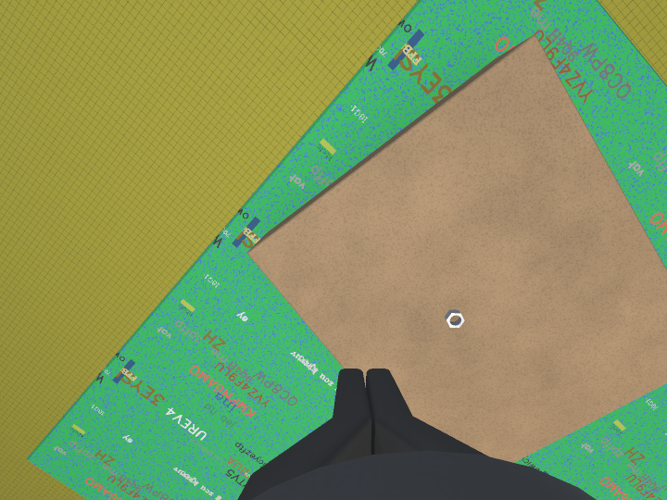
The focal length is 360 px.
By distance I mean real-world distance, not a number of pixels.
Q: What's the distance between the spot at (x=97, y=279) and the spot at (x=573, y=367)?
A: 1182 millimeters
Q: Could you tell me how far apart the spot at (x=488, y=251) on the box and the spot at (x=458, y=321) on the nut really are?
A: 47 millimeters
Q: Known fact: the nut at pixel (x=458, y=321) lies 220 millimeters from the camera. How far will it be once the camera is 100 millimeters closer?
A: 120 millimeters
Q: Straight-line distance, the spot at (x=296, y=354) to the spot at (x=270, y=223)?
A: 108 millimeters
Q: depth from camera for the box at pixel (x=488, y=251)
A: 210 millimeters
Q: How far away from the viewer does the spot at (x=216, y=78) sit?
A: 891 millimeters
